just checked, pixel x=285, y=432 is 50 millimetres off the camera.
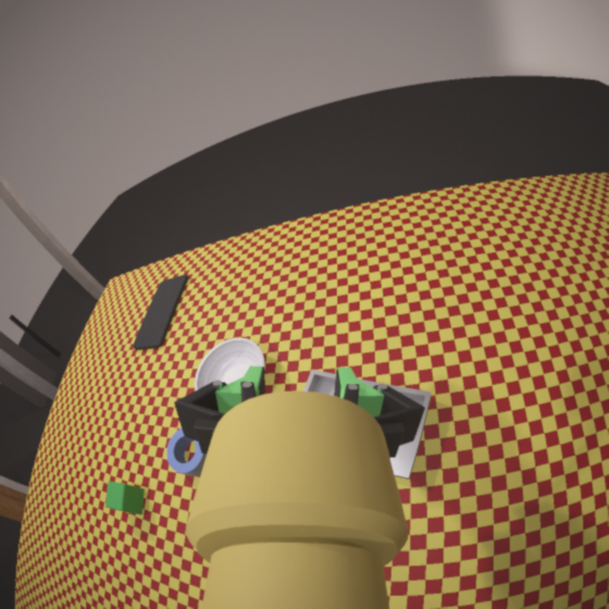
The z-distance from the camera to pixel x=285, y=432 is 50 millimetres.
